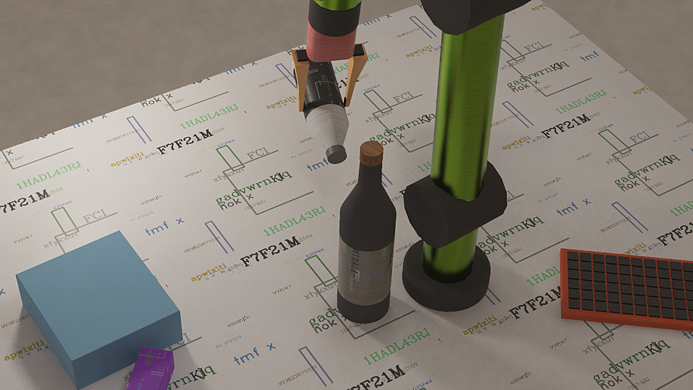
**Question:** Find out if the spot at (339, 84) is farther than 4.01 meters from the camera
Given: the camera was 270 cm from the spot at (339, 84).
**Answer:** no

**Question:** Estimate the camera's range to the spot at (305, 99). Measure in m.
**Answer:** 2.39 meters from the camera.

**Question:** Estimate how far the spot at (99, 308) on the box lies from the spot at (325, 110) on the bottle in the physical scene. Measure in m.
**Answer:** Straight line: 0.58 meters.

